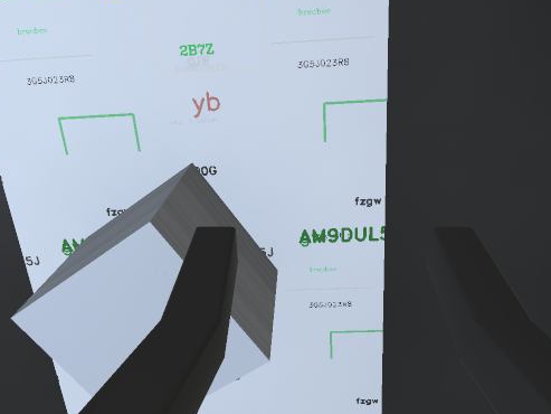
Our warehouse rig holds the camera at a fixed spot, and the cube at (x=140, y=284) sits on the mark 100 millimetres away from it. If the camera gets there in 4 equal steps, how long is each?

25 millimetres

